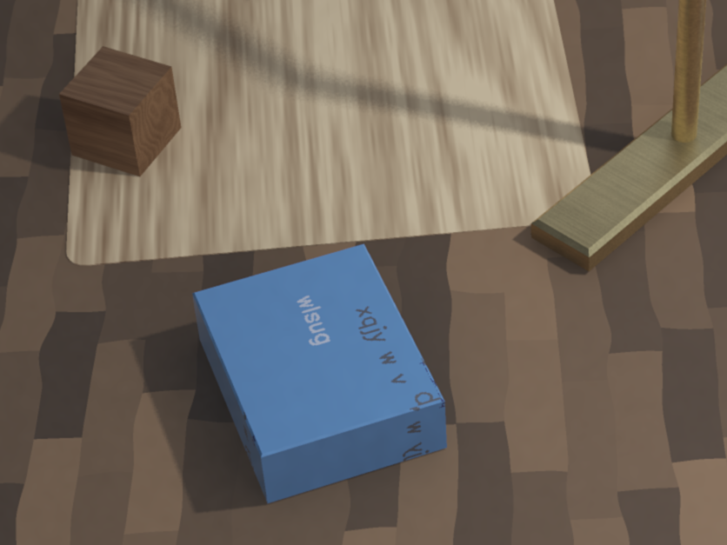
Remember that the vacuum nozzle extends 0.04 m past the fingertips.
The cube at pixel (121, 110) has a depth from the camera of 0.87 m.
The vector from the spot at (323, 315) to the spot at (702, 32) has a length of 0.19 m.
